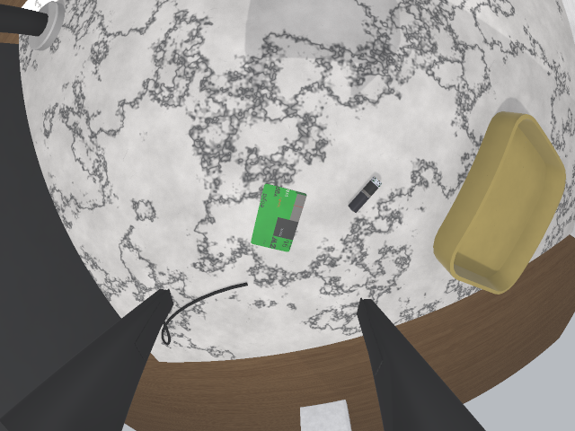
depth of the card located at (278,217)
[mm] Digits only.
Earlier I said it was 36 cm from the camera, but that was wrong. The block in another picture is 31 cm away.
310

